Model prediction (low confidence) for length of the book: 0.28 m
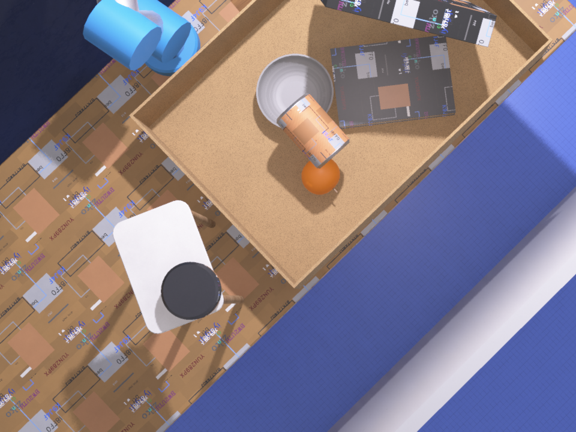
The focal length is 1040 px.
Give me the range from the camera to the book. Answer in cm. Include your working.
Real span ≈ 20.6 cm
Opposite edges: (334, 88), (450, 74)
Apparent span = √((450 − 334)² + (88 − 74)²) = 117 px
Depth = focal length × real span ÷ apparent span = 1040 × 20.6 ÷ 117 = 183.1 cm
